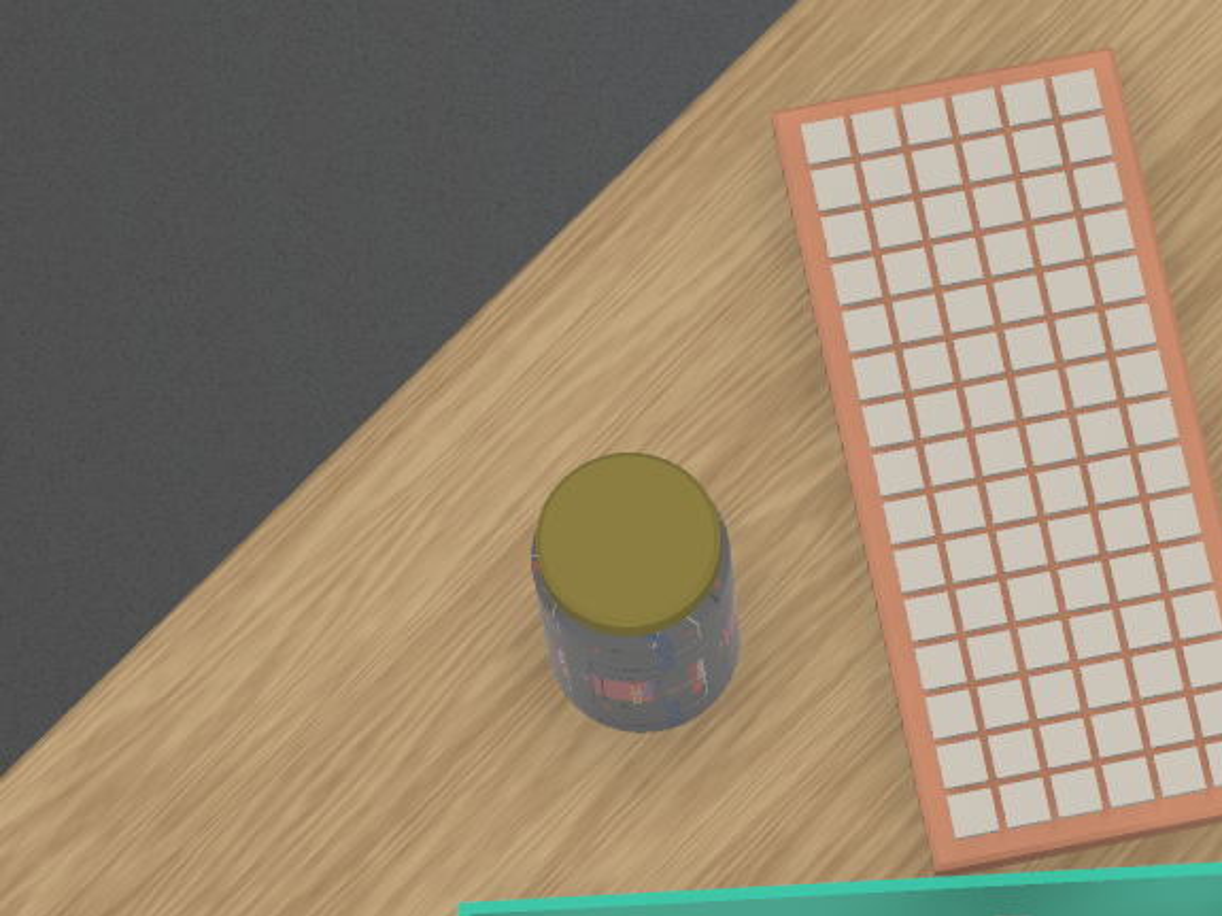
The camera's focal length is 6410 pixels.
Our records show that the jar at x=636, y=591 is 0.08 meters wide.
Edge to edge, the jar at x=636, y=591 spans 0.08 meters.
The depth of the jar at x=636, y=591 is 2.6 meters.
